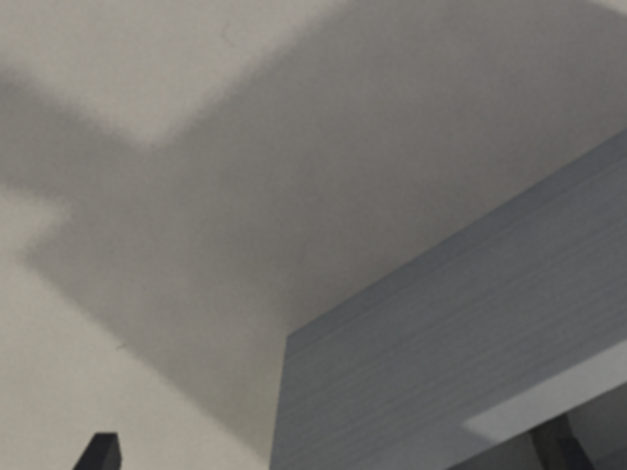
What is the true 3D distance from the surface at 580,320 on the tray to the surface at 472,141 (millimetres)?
Roughly 44 millimeters.
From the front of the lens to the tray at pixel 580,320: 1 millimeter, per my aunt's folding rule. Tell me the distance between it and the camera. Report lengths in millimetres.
Roughly 114 millimeters. The 1 millimeter figure must have the wrong number or unit.
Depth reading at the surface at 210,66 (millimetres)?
138 millimeters or so.
